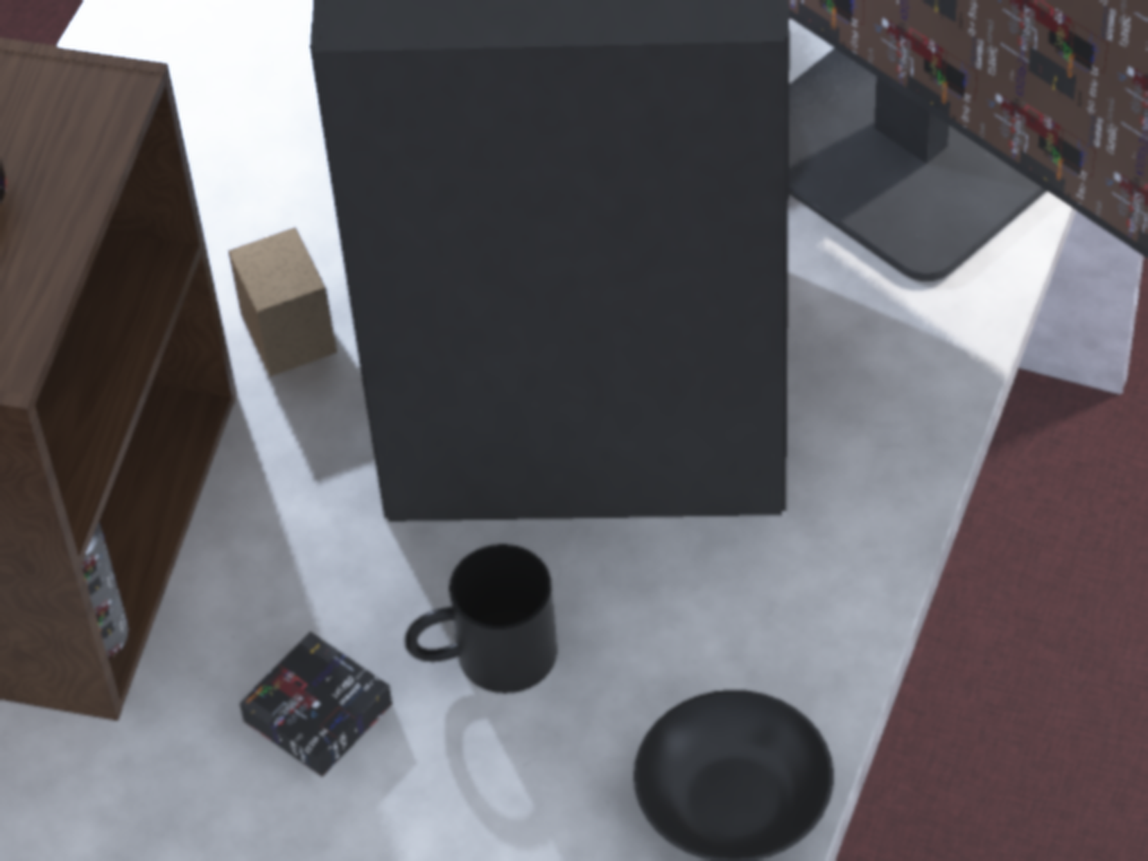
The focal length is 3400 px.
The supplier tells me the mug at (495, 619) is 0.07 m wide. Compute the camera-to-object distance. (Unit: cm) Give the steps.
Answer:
True span = 7.0 cm (given)
Edge pixels: (448, 593), (556, 642)
Span in pixels = √((556 − 448)² + (642 − 593)²) = 119 px
Distance = focal length × true span / span in pixels = 3400 × 7.0 / 119 = 200.0 cm
